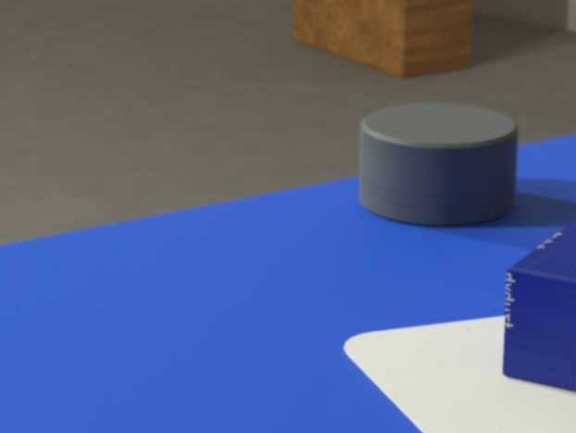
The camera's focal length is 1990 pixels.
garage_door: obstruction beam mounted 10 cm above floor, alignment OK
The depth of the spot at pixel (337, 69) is 373 cm.
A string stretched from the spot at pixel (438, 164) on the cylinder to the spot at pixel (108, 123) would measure 282 cm.
